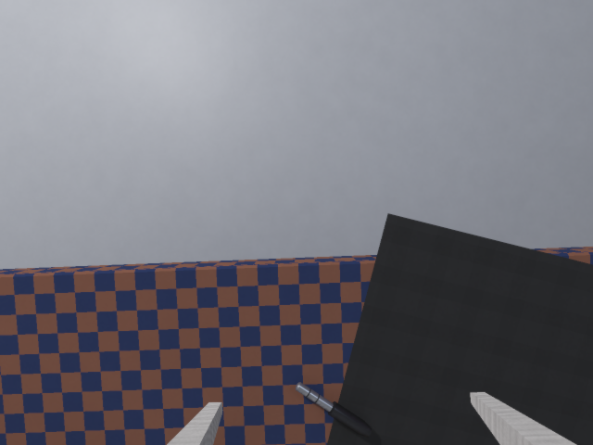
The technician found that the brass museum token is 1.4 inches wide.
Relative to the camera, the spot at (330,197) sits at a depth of 44.2 inches.
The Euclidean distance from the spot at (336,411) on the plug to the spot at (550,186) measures 45.9 inches.
